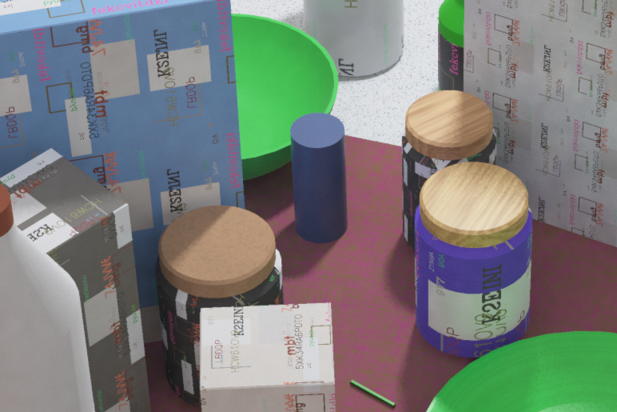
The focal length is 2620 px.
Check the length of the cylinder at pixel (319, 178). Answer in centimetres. 9
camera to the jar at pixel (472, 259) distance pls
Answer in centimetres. 166
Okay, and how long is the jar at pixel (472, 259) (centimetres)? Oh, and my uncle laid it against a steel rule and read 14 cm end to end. 14
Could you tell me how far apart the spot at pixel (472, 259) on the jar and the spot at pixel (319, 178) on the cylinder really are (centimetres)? 17
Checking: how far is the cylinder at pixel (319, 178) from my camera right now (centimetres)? 193
